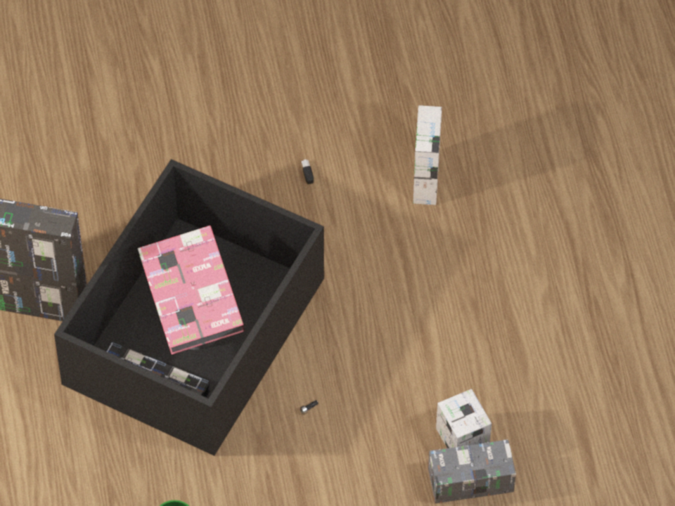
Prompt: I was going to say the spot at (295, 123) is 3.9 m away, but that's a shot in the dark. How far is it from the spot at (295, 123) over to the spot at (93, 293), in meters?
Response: Roughly 0.59 m.

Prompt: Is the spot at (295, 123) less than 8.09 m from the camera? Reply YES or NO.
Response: YES

